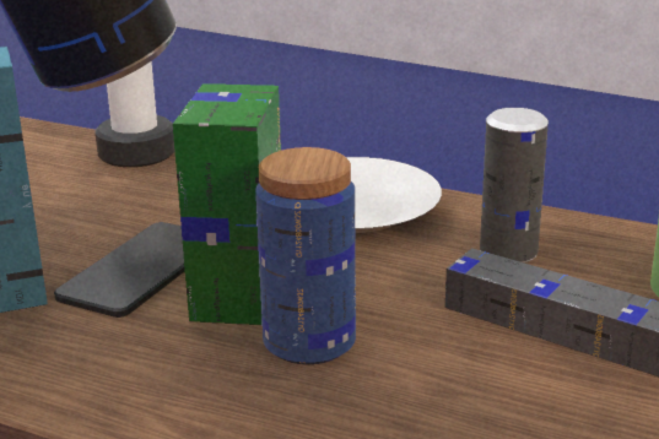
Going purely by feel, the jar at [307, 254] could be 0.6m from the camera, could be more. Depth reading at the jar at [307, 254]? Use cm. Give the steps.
Physical size ≈ 16.2 cm
Opposite edges: (303, 147), (312, 363)
Size in pixels = sqrt((312 - 303)^2 + (363 - 147)^2) = 216 px
Focal length ≈ 1030 px
Distance from the camera = focal length * physical size / size in pixels = 1030 * 16.2 / 216 = 77.2 cm
